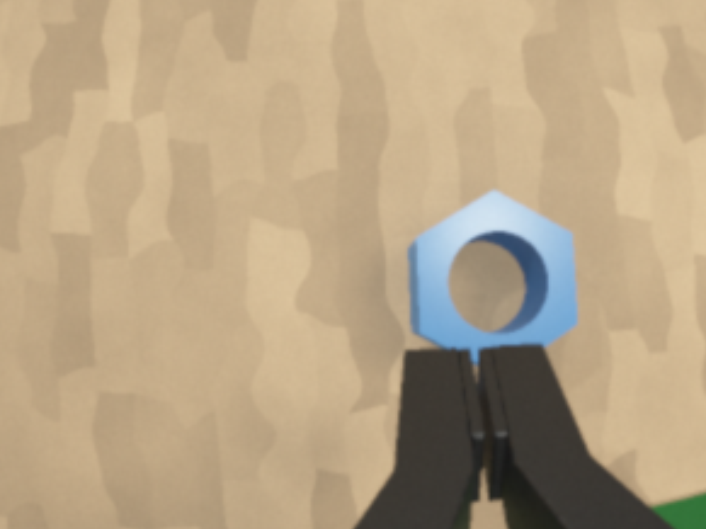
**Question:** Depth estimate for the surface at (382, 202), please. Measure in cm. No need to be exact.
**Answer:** 17

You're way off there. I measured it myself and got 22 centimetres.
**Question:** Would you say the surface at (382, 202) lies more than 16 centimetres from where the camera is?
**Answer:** yes

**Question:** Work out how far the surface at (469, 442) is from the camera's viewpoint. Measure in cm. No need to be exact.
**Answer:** 12

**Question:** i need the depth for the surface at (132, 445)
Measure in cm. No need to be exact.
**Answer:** 21

